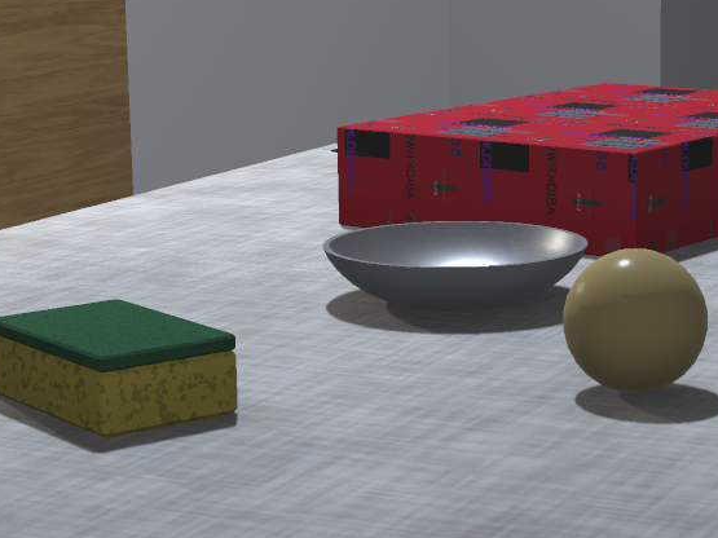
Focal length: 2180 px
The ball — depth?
826 mm

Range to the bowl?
1085 mm

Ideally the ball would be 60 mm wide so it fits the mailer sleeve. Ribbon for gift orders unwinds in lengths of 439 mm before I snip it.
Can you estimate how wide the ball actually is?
55 mm

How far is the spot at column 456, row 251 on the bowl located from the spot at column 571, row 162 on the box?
98 mm

